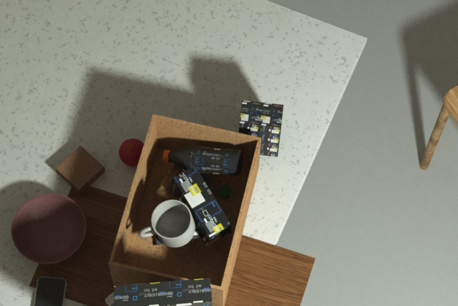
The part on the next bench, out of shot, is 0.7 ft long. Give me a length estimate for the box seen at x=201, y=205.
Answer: The span of the box seen at x=201, y=205 along its longest direction is 0.6 ft.
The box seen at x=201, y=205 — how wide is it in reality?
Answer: Width-wise, the box seen at x=201, y=205 comes in at 0.2 ft.
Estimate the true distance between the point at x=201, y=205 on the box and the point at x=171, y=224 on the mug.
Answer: Straight-line distance, the point at x=201, y=205 on the box to the point at x=171, y=224 on the mug: 0.3 ft.
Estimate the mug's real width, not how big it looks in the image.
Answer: The mug has a width of 0.3 ft.
